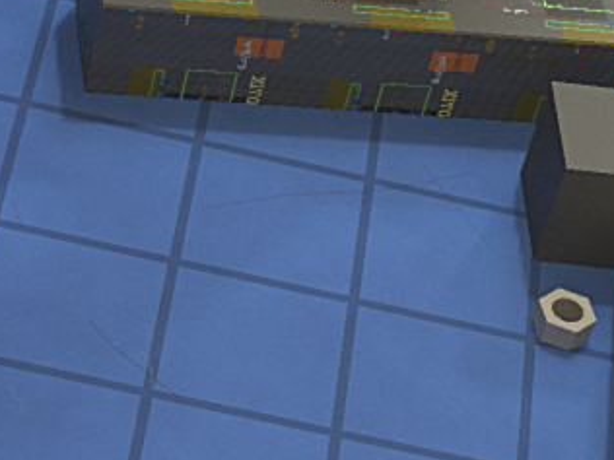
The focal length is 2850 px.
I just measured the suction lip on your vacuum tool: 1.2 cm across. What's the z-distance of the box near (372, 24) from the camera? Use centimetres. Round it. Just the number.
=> 90
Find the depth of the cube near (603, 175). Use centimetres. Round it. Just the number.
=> 86
